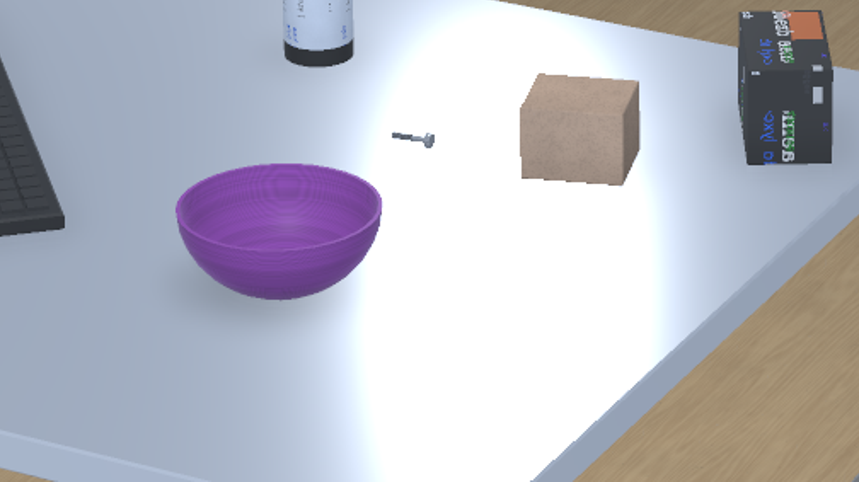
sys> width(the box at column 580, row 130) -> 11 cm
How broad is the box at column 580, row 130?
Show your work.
Actual size = 11.0 cm (your figure)
There's nothing to calculate: the width is 11.0 cm.
